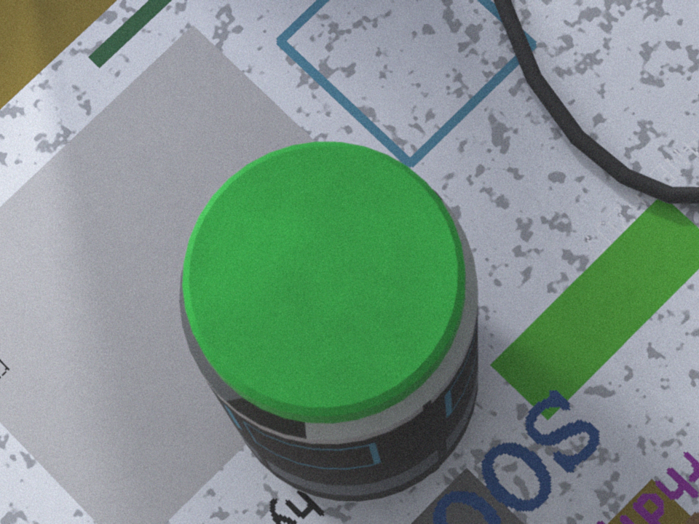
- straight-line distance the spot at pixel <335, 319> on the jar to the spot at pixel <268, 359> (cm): 2.1
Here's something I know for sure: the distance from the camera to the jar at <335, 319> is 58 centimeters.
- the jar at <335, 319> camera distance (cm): 58
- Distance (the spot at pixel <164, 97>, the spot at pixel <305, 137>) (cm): 5.2
